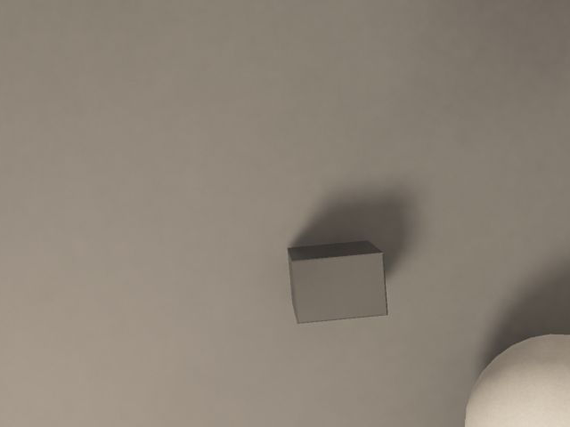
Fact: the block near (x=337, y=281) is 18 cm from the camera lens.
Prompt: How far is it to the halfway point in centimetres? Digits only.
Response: 9

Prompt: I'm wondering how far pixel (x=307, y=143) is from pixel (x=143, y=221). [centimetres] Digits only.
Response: 5.1

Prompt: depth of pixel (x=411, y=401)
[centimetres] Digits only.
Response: 20.9

